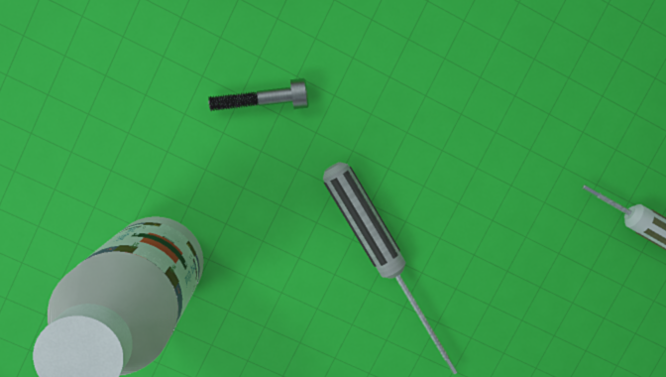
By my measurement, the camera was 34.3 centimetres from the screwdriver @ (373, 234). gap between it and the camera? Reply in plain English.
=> Measured from the camera, the screwdriver @ (373, 234) is 34.3 centimetres away.
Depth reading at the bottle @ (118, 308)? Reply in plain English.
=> The depth of the bottle @ (118, 308) is 24.5 centimetres.
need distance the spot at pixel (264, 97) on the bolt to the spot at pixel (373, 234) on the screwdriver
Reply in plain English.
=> The vector from the spot at pixel (264, 97) on the bolt to the spot at pixel (373, 234) on the screwdriver has a length of 8.9 centimetres.
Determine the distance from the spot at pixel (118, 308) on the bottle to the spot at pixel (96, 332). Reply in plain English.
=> A string stretched from the spot at pixel (118, 308) on the bottle to the spot at pixel (96, 332) would measure 1.8 centimetres.
